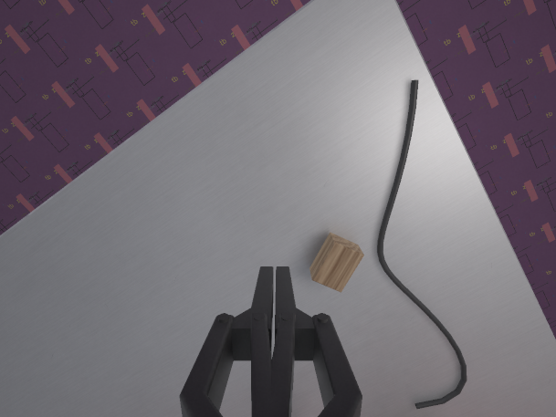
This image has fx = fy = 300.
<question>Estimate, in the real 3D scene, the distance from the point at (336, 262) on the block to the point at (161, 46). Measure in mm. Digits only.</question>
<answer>1043</answer>
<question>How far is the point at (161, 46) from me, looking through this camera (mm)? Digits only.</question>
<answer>1015</answer>
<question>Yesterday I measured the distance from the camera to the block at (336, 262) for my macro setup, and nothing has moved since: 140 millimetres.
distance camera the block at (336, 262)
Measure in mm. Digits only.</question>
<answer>140</answer>
